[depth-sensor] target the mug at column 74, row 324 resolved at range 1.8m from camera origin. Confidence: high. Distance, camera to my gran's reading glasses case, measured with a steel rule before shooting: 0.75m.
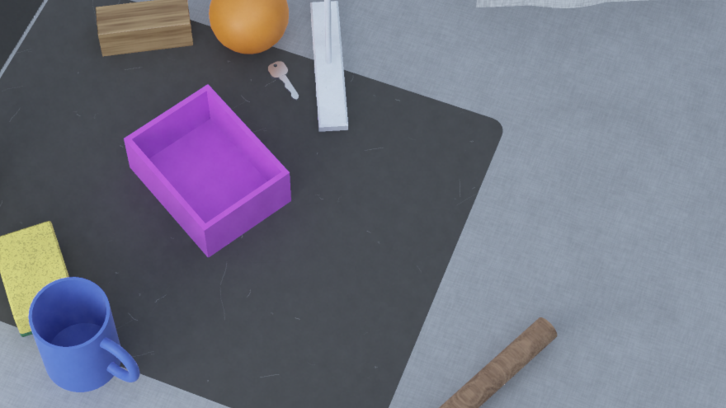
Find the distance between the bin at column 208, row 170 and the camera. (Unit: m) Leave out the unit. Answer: 1.9
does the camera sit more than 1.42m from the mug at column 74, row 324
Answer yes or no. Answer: Yes
